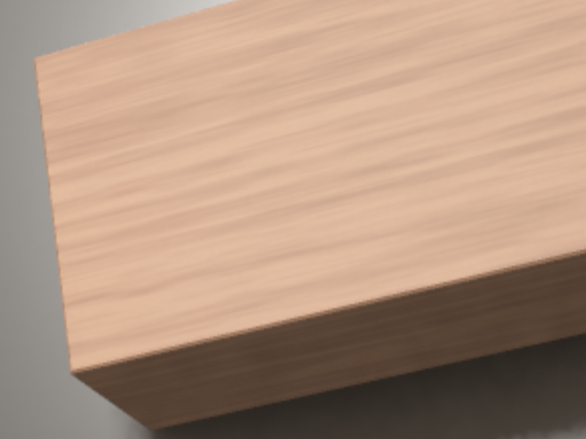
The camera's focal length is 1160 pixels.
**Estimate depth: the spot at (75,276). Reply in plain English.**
In camera coordinates, the spot at (75,276) has a depth of 15.2 cm.

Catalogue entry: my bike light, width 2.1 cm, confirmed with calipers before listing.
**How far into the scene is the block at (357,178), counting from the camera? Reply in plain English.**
The block at (357,178) sits 15 cm from the camera.

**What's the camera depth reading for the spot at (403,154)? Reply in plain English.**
The depth at the spot at (403,154) is 15 cm.

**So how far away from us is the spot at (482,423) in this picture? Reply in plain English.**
Relative to the camera, the spot at (482,423) sits at a depth of 17.2 cm.

